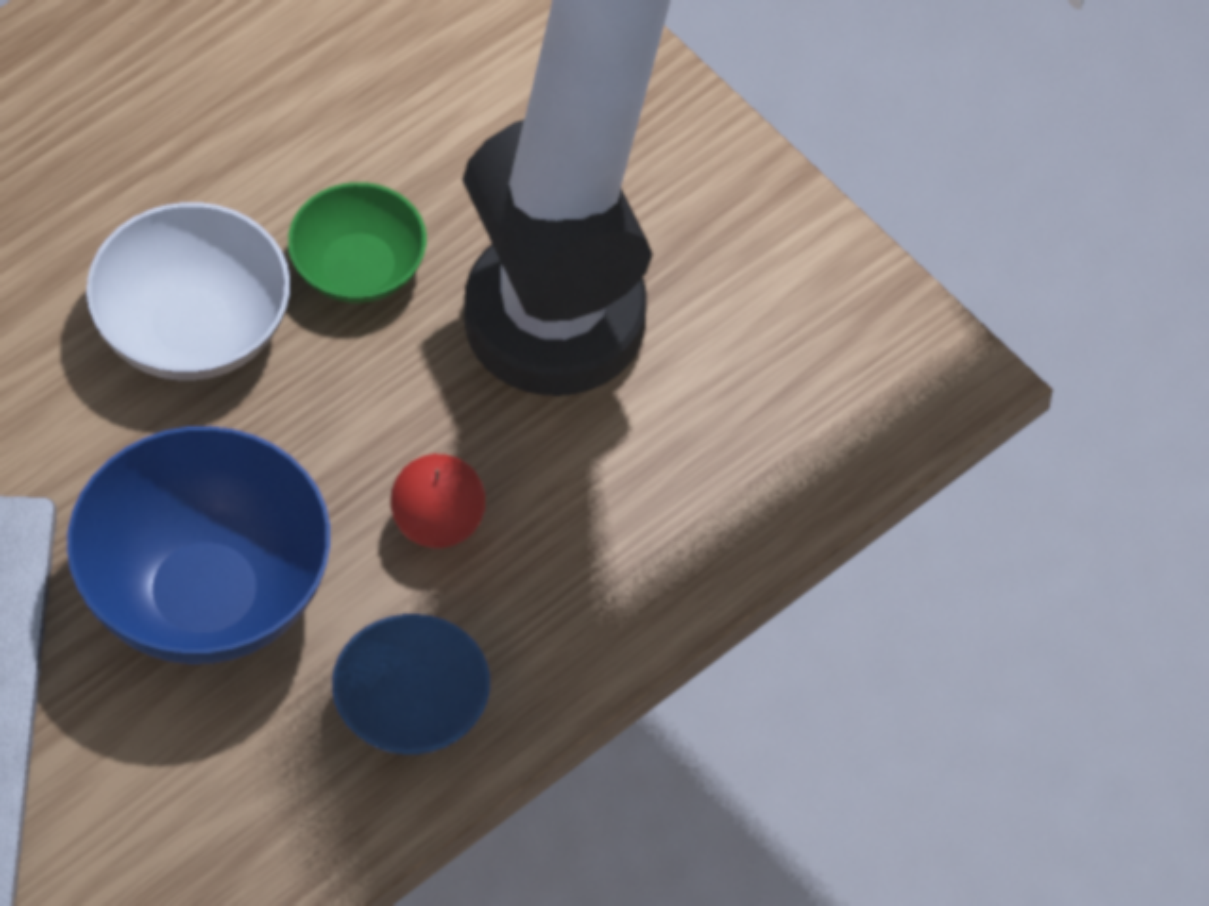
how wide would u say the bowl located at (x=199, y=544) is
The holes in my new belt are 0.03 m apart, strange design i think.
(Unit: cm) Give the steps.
Depth ≈ 320.0 cm
Opposite edges: (67, 545), (329, 545)
Apparent size = 329 − 67 = 262 px
Focal length ≈ 4830 px
Physical size = depth × apparent size ÷ focal length = 320.0 × 262 ÷ 4830 = 17.4 cm
